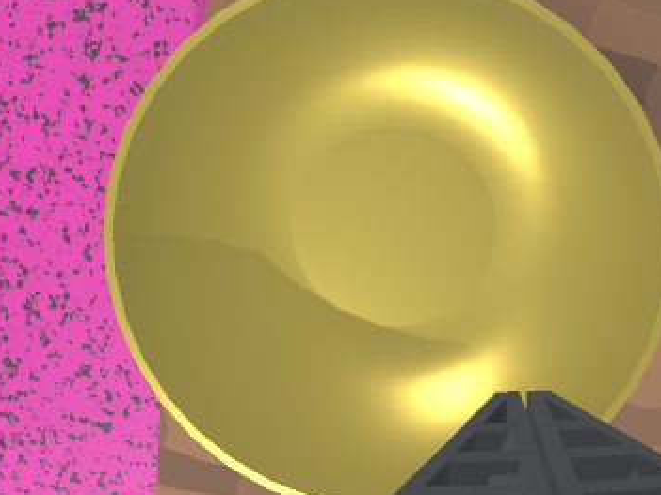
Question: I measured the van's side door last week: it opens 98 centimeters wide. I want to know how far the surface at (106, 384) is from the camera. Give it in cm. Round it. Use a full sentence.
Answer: The surface at (106, 384) has a depth from the camera of 30 centimeters.

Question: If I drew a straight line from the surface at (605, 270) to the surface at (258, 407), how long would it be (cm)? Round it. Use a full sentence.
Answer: Measured in 3D, the distance from the surface at (605, 270) to the surface at (258, 407) is 12 centimeters.

